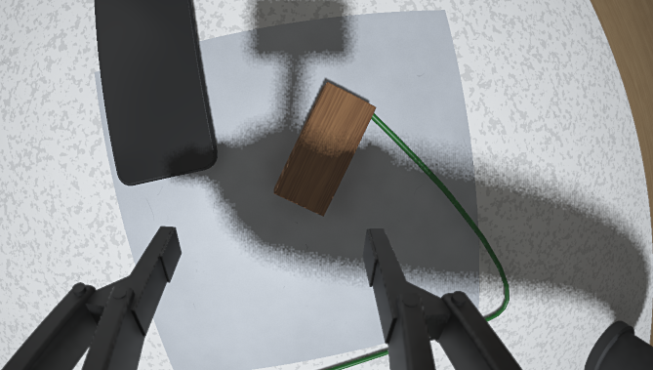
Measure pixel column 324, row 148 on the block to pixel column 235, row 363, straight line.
181 mm
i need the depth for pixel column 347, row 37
225 mm
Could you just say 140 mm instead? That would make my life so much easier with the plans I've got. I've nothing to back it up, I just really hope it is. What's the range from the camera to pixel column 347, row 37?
225 mm
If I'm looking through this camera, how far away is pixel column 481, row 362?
75 mm
